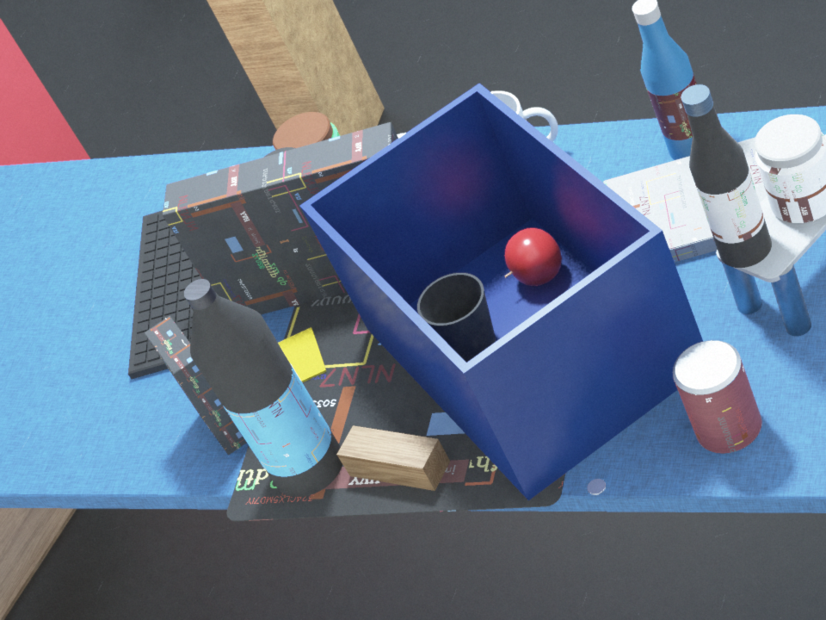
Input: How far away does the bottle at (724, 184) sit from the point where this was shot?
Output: Approx. 2.02m
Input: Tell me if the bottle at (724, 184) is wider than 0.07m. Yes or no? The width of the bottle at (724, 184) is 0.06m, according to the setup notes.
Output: No
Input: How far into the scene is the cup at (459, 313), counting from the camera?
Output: Approx. 2.38m
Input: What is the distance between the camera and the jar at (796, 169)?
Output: Approx. 2.14m
